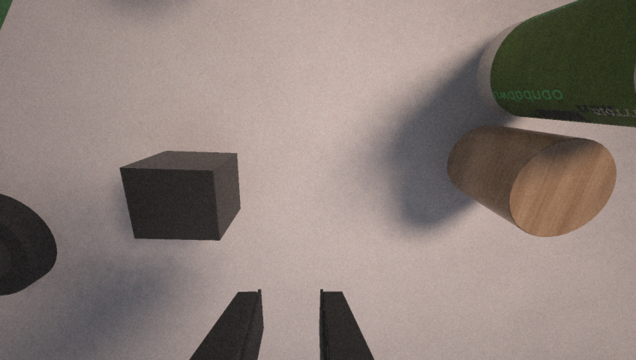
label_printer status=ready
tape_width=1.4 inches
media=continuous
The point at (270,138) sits 7.8 inches from the camera.
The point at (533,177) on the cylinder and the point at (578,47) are 2.5 inches apart.
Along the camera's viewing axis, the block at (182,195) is 6.1 inches out.
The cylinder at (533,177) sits 5.4 inches from the camera.
